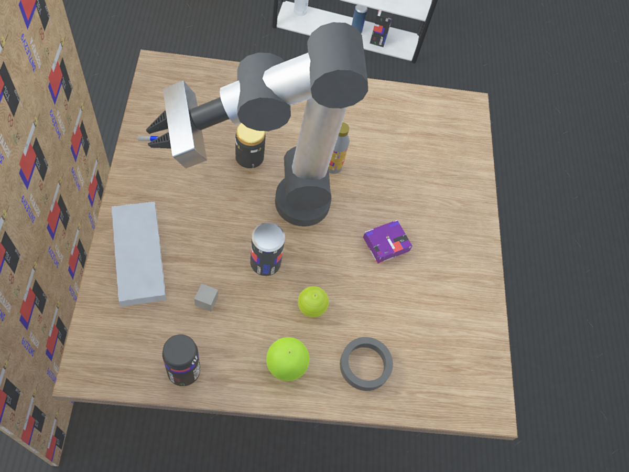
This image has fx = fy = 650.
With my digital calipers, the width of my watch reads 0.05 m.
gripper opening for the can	0.06 m
